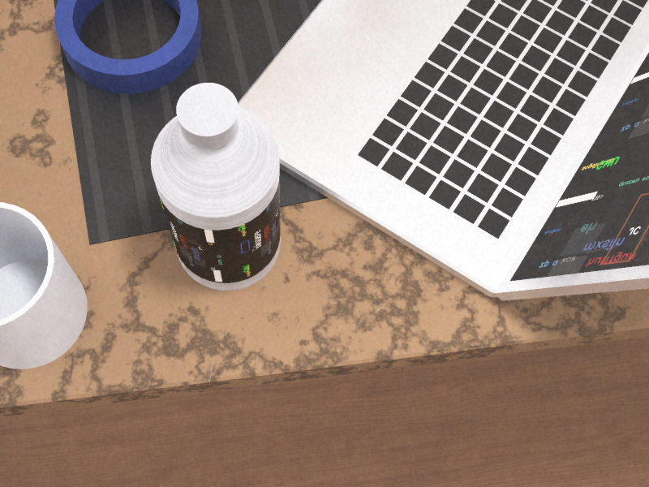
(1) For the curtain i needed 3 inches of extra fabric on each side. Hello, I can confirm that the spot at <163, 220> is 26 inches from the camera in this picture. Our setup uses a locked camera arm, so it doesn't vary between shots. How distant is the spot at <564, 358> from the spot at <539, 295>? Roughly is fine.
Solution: 38 inches
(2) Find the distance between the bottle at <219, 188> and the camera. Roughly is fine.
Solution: 20 inches
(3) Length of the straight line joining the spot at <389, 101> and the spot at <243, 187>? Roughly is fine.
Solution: 9 inches
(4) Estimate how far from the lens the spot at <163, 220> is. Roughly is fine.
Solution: 26 inches
